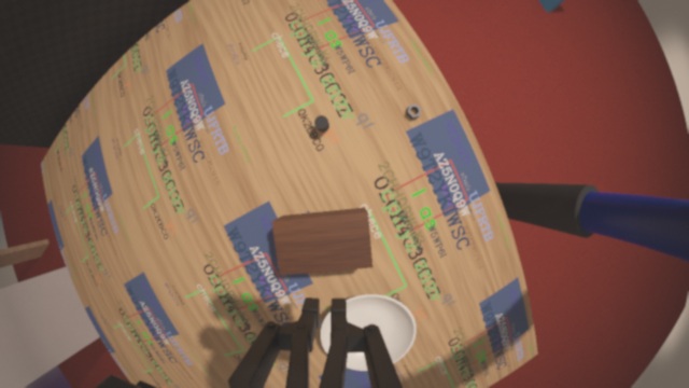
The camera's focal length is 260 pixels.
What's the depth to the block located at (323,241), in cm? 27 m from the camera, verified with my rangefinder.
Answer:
That 27 m doesn't fit this picture. I'd estimate 26.6 cm.
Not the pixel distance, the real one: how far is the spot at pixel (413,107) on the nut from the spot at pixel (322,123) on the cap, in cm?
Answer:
11.6 cm
